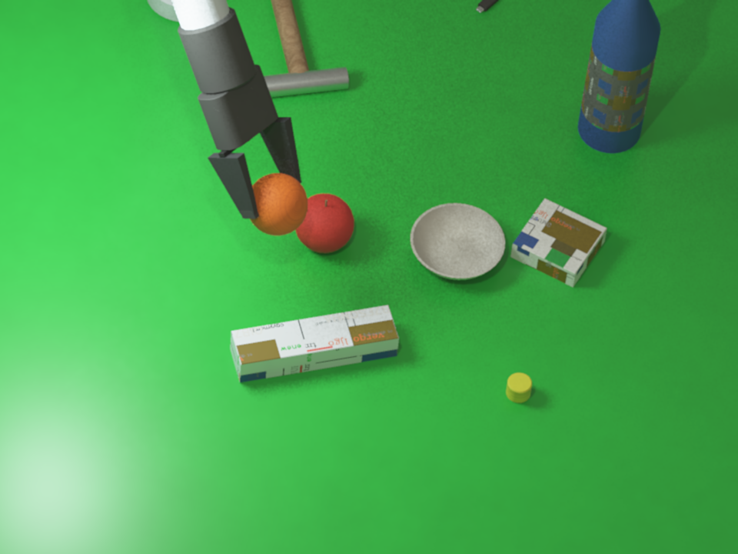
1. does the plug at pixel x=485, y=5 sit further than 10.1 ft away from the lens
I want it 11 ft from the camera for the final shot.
Yes.
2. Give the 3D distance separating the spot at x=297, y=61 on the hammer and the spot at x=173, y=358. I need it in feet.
Looks like 1.5 ft.
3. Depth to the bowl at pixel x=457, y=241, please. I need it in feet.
Around 13.9 ft.
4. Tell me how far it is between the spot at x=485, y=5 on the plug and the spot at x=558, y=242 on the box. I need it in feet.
About 1.3 ft.
